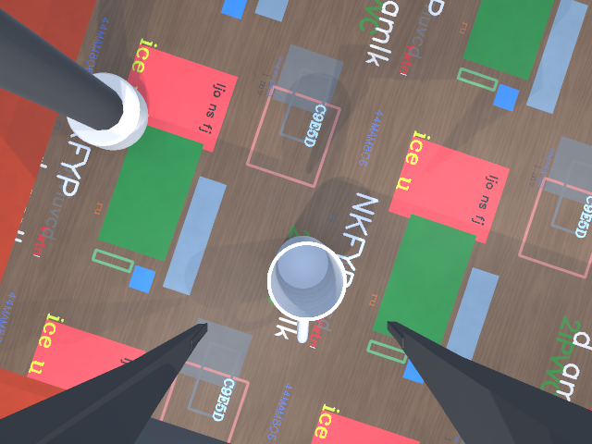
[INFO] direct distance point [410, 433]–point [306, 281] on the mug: 23.9 cm
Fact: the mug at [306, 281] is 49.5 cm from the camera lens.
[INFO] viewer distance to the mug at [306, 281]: 49.5 cm
